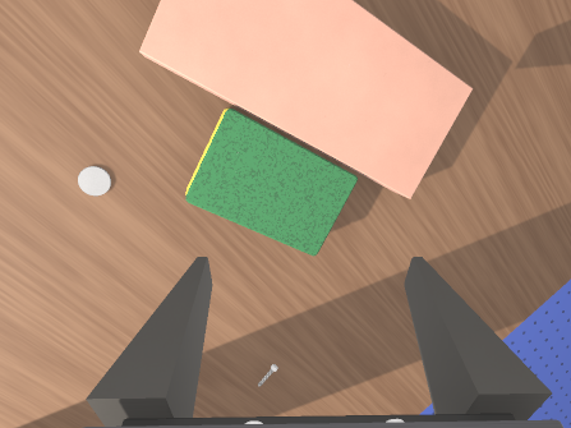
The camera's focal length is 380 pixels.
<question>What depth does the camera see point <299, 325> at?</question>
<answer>30.6 cm</answer>
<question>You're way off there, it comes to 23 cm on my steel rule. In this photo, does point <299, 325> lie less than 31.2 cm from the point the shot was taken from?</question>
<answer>Yes</answer>
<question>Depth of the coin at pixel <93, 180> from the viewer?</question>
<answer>18.2 cm</answer>
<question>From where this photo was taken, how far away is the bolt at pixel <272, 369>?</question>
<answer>23 cm</answer>
